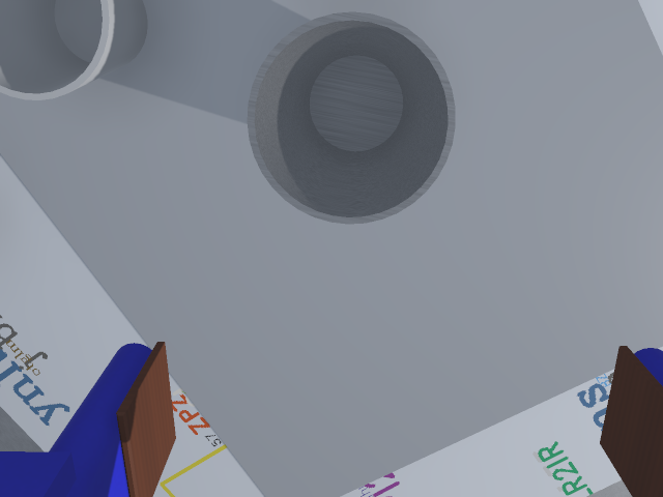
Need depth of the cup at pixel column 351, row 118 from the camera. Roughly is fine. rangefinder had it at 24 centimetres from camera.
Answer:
24 centimetres.
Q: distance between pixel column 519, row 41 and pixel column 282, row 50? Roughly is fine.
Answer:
~11 centimetres.
